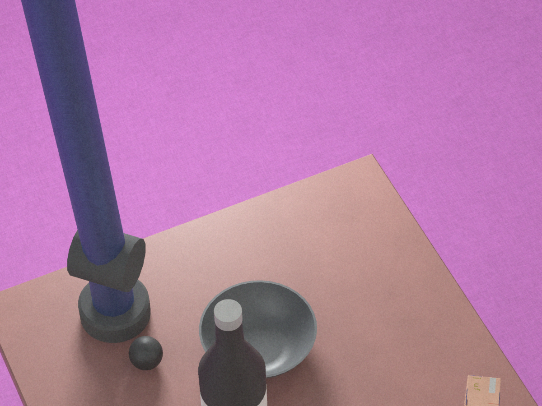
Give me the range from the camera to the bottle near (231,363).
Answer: 1.89 meters from the camera.
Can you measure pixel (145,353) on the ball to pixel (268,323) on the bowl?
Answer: About 0.17 meters.
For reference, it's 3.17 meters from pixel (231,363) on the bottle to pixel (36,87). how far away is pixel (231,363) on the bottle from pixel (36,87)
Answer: 3.17 meters
